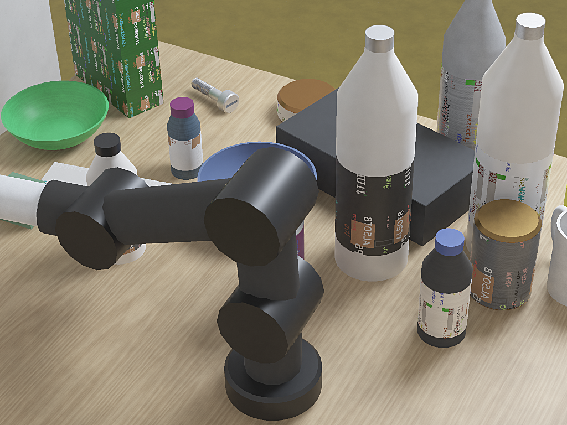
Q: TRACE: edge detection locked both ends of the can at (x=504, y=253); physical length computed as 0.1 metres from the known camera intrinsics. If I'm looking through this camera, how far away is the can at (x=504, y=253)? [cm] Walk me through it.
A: Real size = 10.0 cm (given)
Edges: (495, 309), (511, 200)
Size in pixels = √((511 - 495)² + (309 - 200)²) = 110 px
Focal length ≈ 1210 px
Depth = focal length · real size / size in pixels = 1210 · 10.0 / 110 = 110.0 cm
